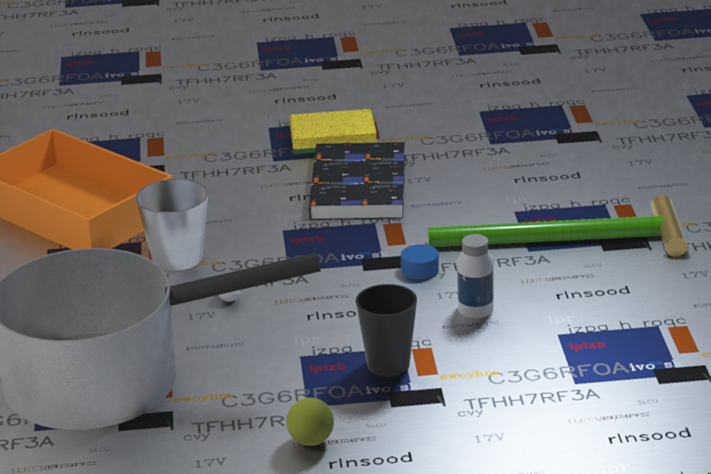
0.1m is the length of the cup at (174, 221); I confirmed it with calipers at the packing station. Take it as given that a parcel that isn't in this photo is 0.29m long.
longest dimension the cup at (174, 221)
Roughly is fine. 0.1m
